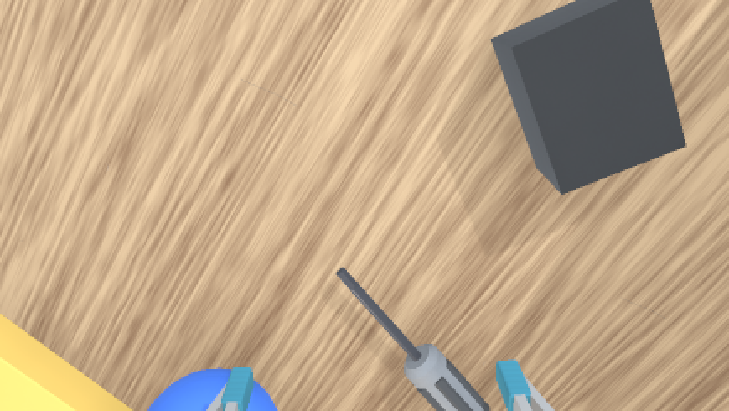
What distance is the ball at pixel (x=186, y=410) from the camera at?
21.9 cm.
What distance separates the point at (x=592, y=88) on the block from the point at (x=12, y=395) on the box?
29 cm.
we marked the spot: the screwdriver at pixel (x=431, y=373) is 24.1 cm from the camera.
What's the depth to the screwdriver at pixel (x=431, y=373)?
24.1 cm.
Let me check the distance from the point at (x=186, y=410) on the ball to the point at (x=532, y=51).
19.8 cm.
